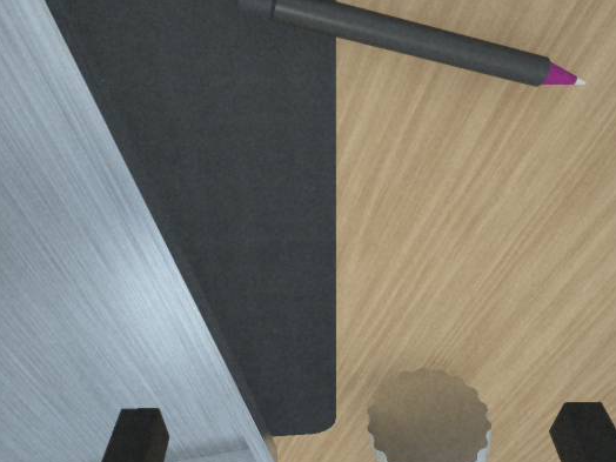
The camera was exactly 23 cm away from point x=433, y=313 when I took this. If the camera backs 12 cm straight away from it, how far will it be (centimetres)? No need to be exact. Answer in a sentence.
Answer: That comes to 35 cm.
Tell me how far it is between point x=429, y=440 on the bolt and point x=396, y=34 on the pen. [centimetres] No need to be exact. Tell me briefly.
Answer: Straight line: 17 cm.
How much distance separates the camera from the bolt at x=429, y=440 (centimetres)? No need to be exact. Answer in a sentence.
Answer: The camera is 22 cm from the bolt at x=429, y=440.
